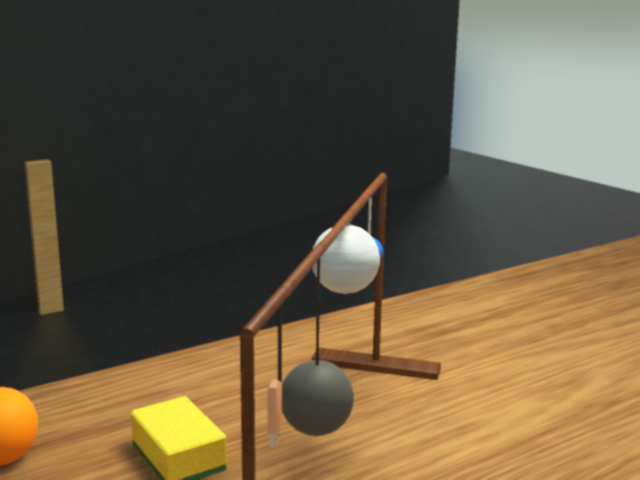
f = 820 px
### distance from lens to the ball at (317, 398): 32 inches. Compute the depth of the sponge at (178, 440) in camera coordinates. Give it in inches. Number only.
36.1

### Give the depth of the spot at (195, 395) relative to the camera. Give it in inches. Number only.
43.7

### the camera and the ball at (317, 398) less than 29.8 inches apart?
Nope.

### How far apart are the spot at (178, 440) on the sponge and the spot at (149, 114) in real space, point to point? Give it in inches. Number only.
142

